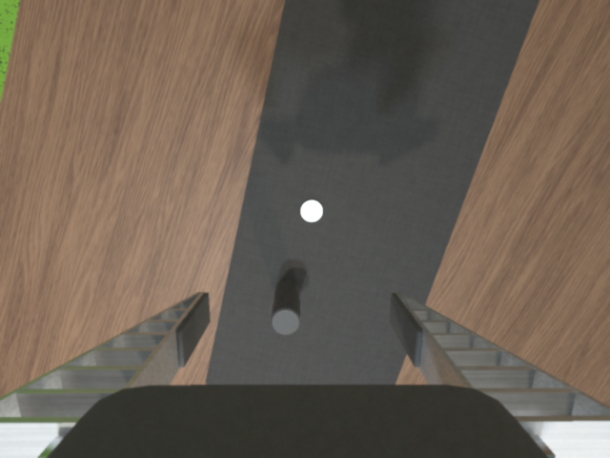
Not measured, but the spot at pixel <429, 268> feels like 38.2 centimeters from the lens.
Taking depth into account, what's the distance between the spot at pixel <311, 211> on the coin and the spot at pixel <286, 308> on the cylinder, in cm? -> About 11cm.
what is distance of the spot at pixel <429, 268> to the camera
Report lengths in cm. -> About 36.2cm.
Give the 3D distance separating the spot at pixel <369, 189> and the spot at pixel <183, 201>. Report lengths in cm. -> About 20.6cm.
